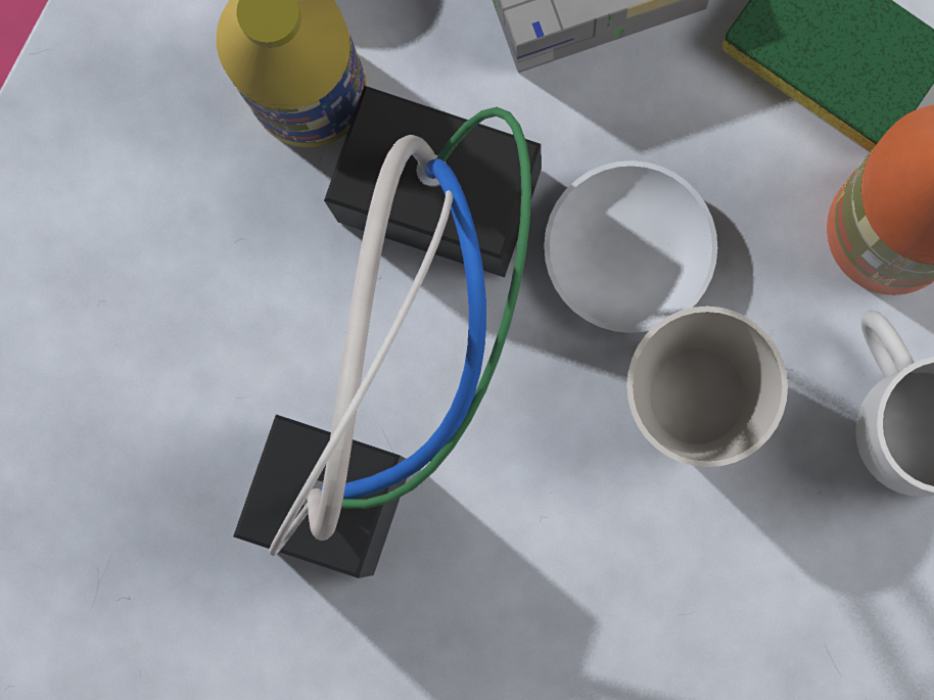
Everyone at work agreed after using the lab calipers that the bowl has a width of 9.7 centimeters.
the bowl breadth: 9.7 centimeters
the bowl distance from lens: 134 centimeters
